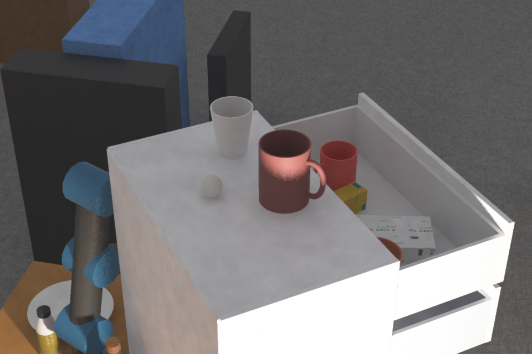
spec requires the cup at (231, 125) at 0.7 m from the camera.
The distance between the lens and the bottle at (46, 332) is 2.09 m.
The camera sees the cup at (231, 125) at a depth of 1.69 m.
